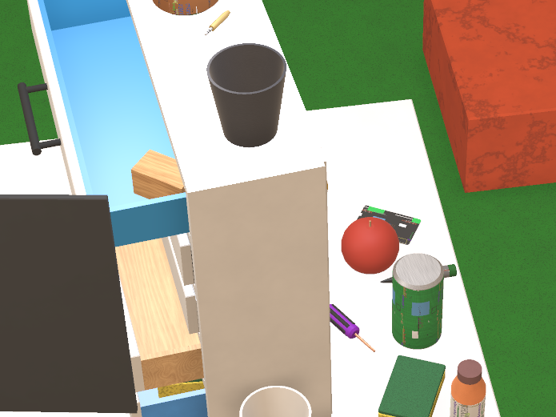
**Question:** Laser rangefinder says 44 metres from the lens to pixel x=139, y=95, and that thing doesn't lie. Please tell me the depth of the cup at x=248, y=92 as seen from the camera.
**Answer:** Approximately 1.96 metres.

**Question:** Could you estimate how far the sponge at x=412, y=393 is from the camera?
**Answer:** Maybe 2.3 metres.

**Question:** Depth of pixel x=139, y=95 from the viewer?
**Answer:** It looks closer to 2.22 metres, so I'd double-check that 44 metres.

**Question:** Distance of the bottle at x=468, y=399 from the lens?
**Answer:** Somewhere near 2.22 metres.

